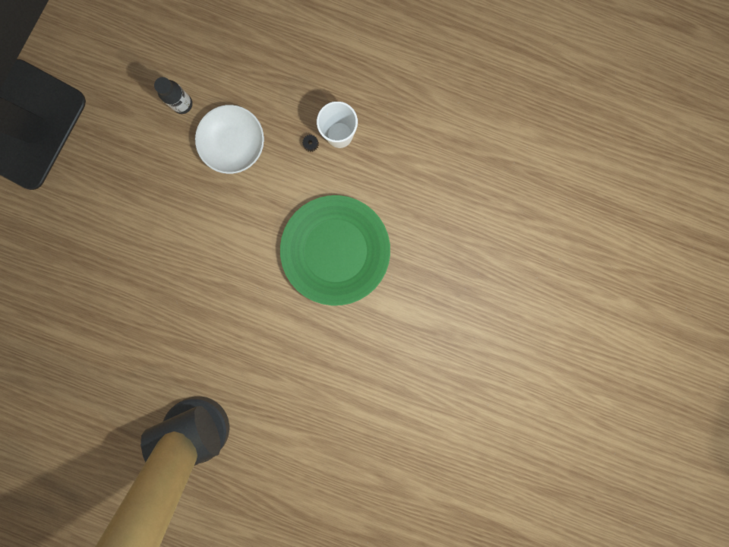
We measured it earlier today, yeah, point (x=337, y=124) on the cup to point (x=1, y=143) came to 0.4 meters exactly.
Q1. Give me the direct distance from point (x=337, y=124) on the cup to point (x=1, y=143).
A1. 0.4 meters

